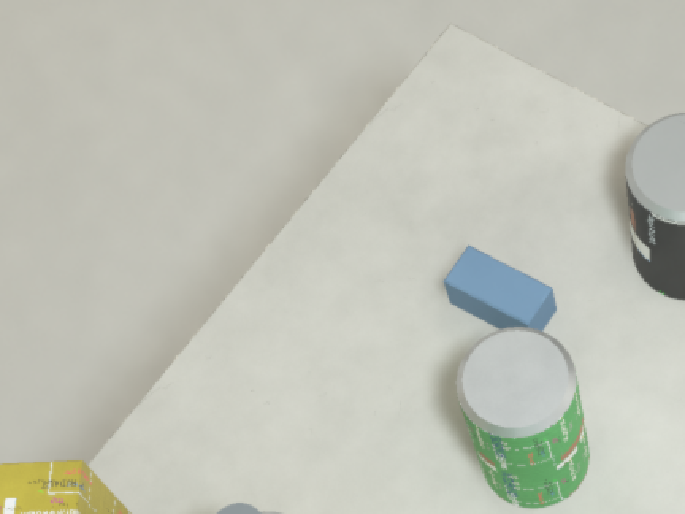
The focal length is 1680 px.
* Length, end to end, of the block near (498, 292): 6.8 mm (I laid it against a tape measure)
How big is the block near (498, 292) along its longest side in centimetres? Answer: 6.8 mm can't be right. It looks like about 6.8 cm.
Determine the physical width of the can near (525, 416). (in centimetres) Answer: Something like 6.2 cm.
